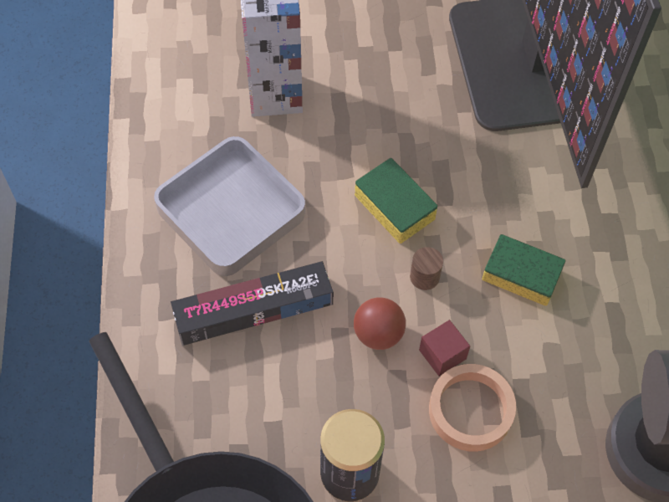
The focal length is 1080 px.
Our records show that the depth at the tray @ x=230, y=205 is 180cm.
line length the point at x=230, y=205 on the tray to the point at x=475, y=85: 48.9cm.
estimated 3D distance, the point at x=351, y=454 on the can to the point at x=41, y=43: 208.1cm.
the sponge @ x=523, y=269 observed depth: 170.8cm.
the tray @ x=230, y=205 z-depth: 180cm.
